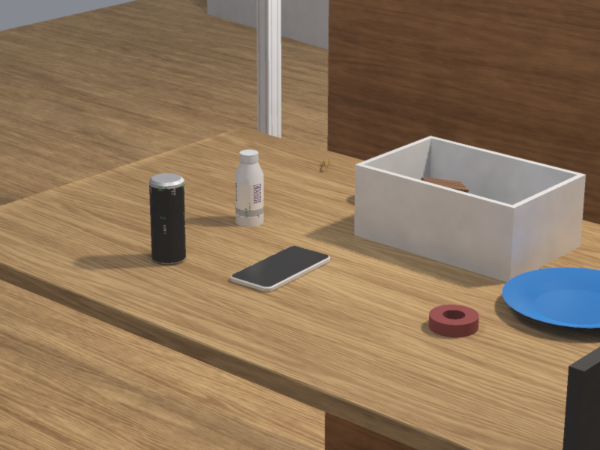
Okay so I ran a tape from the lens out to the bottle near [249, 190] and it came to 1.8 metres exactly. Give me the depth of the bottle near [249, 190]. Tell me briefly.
The distance from the camera to the bottle near [249, 190] is 1.8 metres.
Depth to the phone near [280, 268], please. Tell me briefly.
The phone near [280, 268] has a depth from the camera of 1.7 metres.
